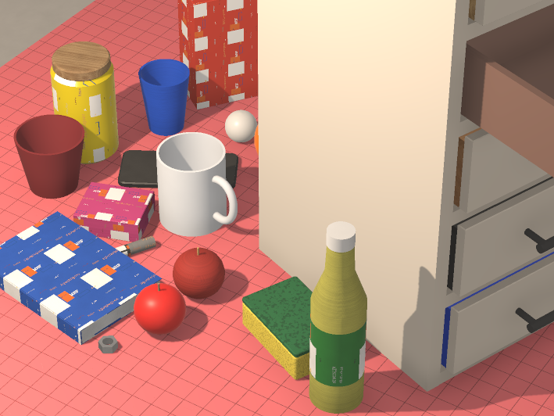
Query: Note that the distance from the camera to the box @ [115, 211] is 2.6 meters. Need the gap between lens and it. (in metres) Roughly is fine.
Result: 2.6 meters
